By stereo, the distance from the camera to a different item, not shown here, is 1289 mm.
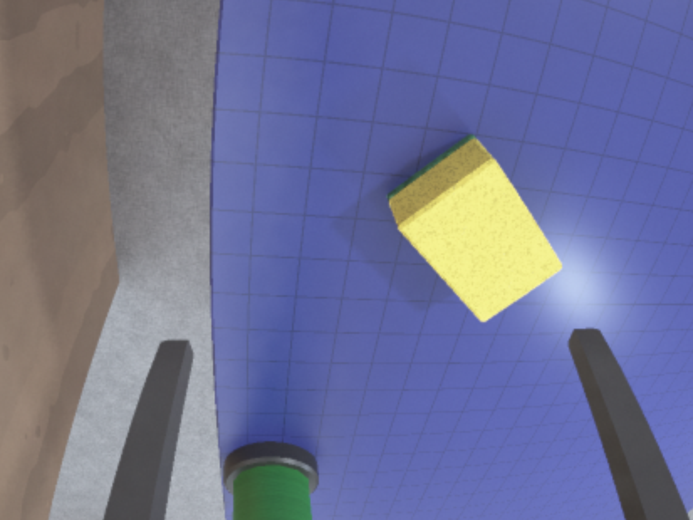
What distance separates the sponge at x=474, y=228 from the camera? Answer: 288 mm
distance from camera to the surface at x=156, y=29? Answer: 977 mm
